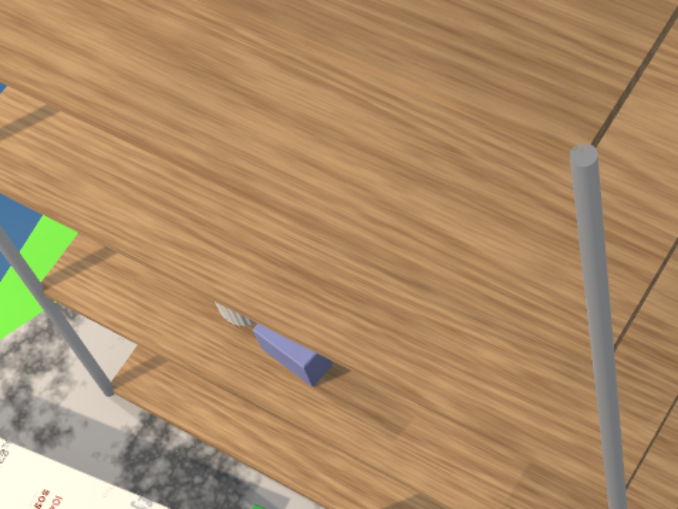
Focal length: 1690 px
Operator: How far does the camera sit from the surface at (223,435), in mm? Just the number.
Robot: 1104
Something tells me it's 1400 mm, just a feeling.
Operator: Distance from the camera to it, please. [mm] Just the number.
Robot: 1104
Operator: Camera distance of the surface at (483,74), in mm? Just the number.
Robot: 513
